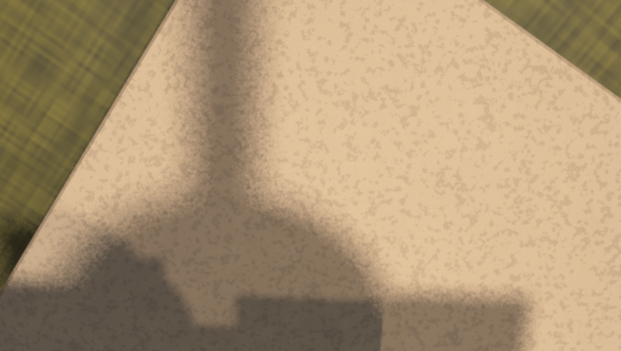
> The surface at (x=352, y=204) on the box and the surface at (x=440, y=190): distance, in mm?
Straight line: 21 mm.
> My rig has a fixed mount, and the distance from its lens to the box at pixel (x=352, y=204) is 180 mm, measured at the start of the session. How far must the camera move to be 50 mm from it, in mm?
Going by the figure you gave, it's 130 mm.
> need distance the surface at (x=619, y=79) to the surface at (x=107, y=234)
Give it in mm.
159 mm
